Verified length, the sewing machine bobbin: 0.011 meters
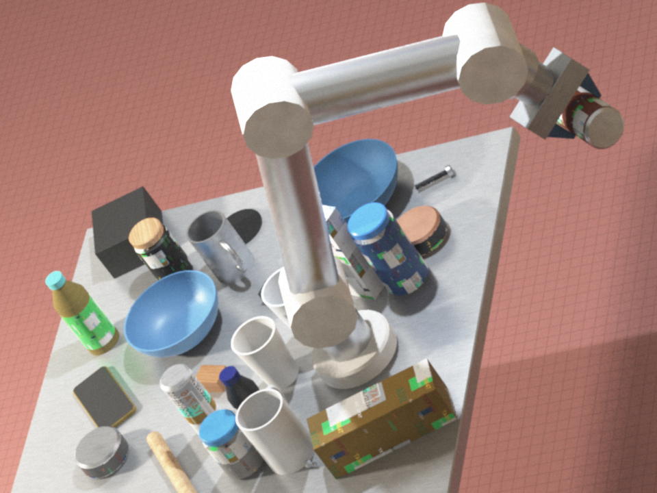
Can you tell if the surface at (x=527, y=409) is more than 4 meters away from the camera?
yes

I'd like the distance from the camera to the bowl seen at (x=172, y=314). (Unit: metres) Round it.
5.4 meters

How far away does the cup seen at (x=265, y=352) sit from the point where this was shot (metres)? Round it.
5.1 meters

